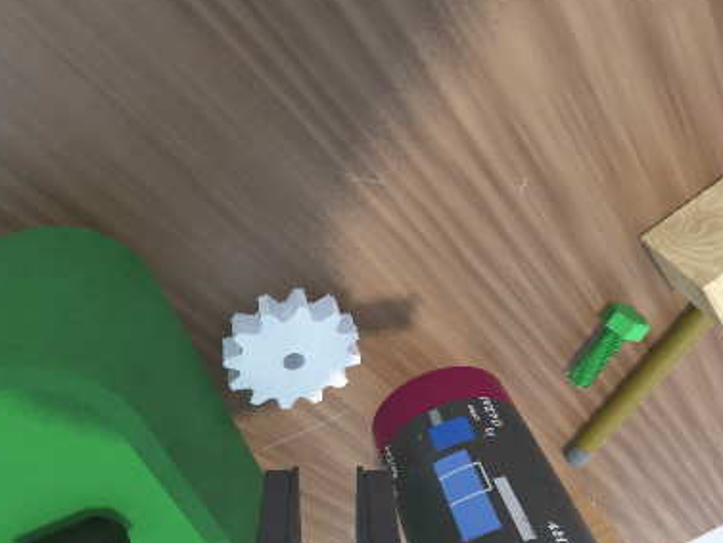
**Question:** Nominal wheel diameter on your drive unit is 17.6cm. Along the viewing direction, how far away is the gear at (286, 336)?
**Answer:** About 16.7cm.

